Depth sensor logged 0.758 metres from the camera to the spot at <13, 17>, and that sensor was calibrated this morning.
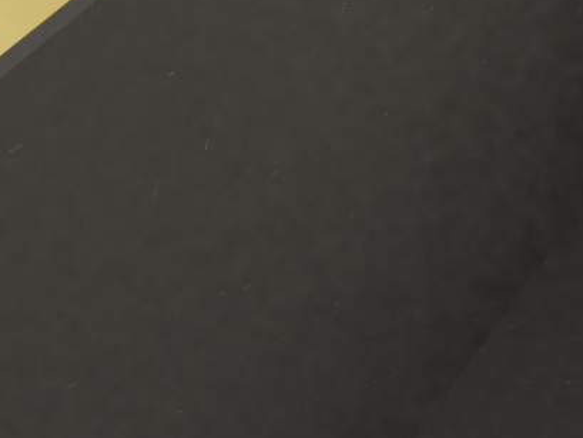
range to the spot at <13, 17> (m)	0.758
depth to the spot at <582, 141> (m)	0.637
